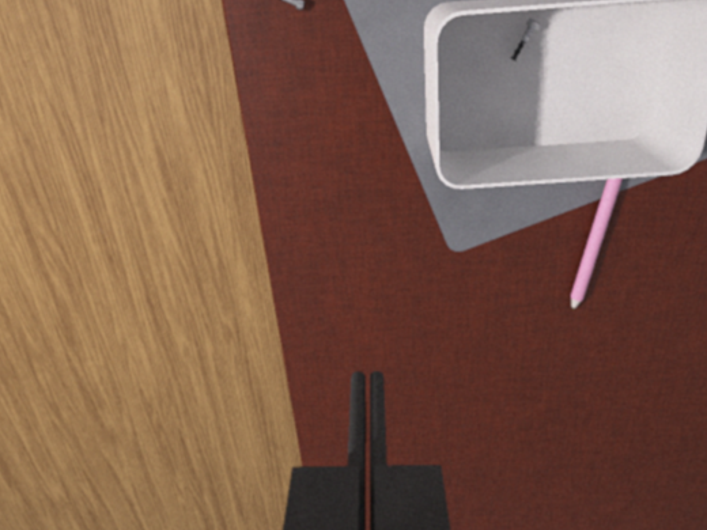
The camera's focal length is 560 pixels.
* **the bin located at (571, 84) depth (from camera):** 39.9 centimetres
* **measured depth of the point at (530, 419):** 56 centimetres
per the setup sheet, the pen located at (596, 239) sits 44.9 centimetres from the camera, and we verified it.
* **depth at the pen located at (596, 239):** 44.9 centimetres
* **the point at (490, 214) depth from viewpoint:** 45.3 centimetres
